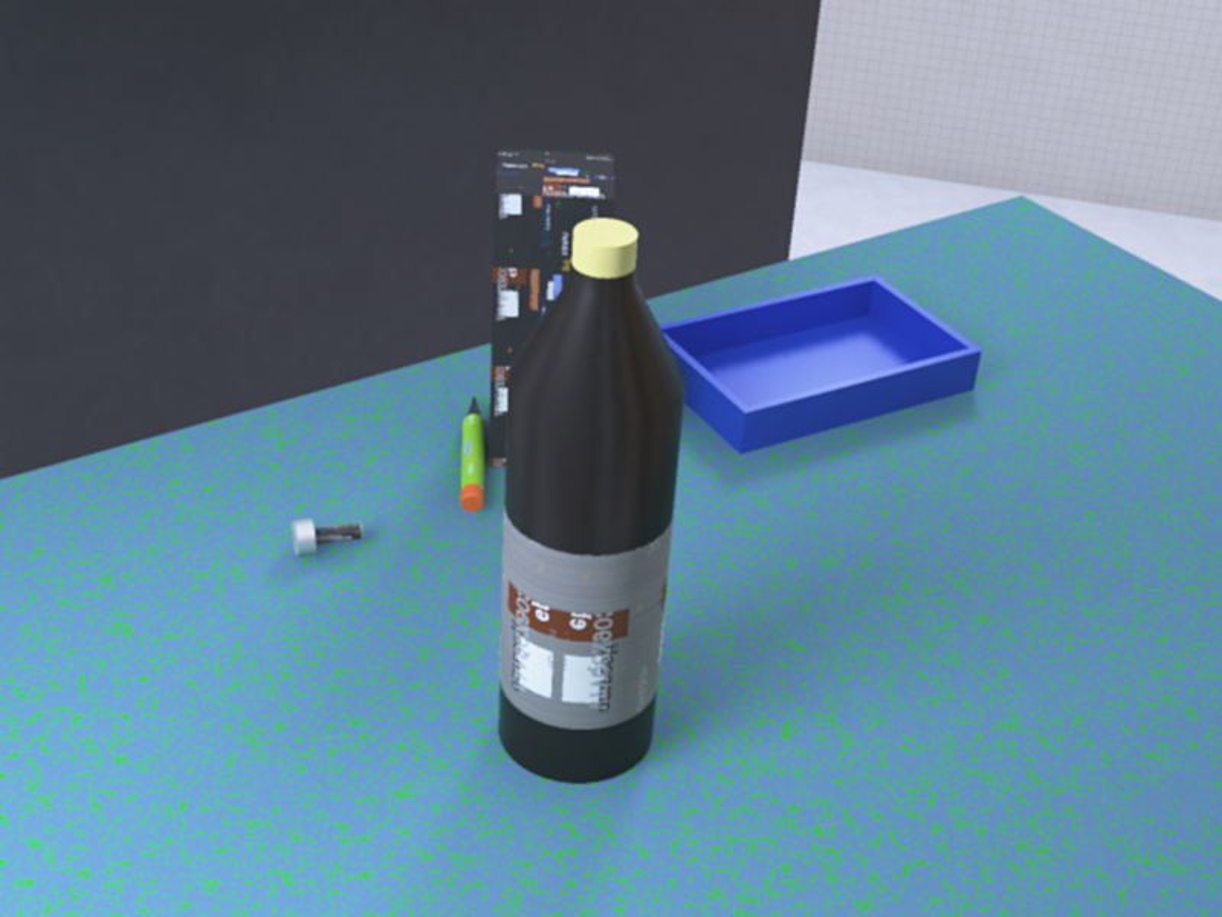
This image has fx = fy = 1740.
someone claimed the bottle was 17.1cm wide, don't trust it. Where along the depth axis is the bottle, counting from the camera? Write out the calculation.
True size ≈ 8.5 cm
Opposite edges: (504, 498), (673, 503)
Size in the image = √((673 − 504)² + (503 − 498)²) = 169 px
Depth = focal length × true size ÷ size in the image = 1740 × 8.5 ÷ 169 = 87.5 cm
